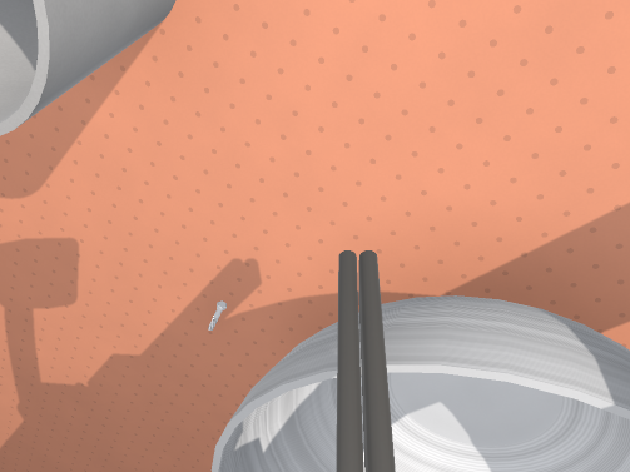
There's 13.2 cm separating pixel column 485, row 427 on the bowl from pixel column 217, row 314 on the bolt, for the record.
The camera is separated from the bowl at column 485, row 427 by 22.4 cm.
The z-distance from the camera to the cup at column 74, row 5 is 10.8 cm.
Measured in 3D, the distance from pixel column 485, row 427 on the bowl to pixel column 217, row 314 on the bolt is 13.2 cm.
